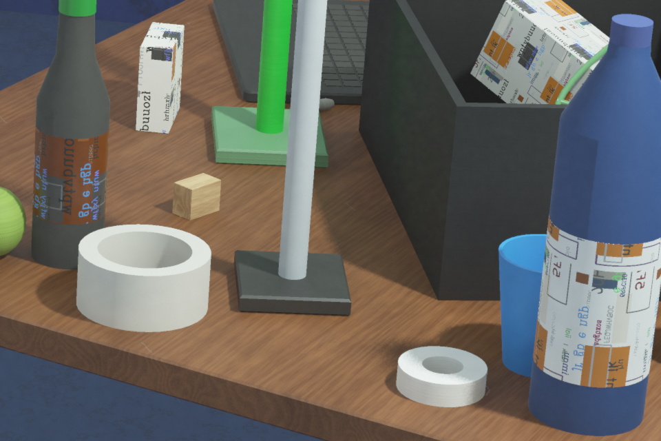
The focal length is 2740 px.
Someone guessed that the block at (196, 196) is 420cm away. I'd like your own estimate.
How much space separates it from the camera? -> 237cm
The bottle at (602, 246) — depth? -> 198cm
